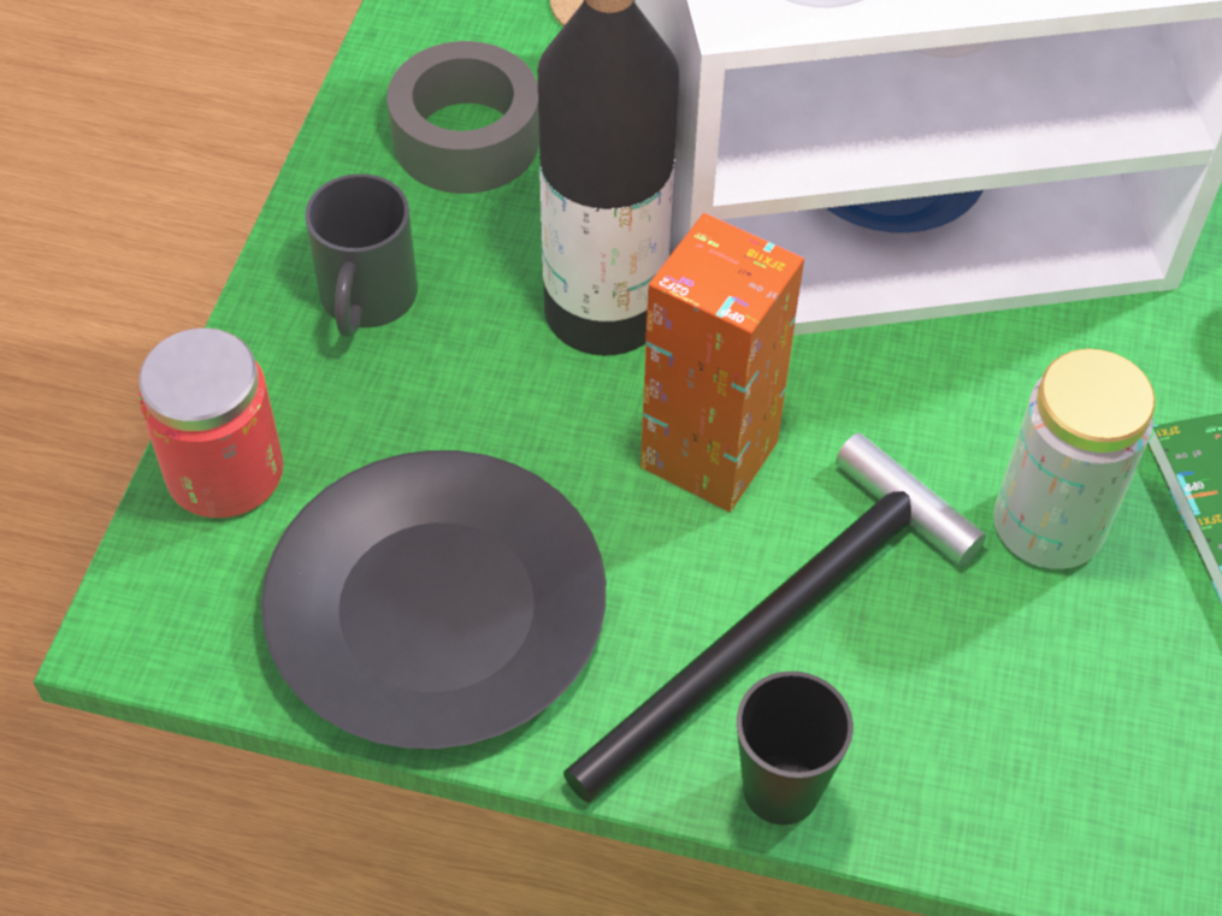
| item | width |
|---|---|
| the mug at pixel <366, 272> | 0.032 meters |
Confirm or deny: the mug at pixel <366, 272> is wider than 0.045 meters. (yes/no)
no
